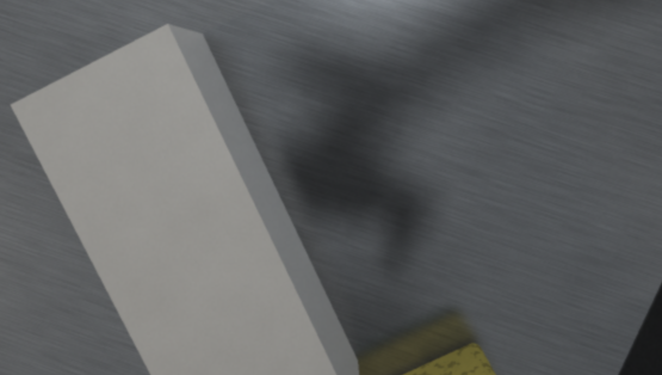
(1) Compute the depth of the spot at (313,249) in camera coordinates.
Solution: About 0.227 metres
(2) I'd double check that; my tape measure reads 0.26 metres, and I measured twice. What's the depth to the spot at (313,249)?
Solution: 0.26 metres
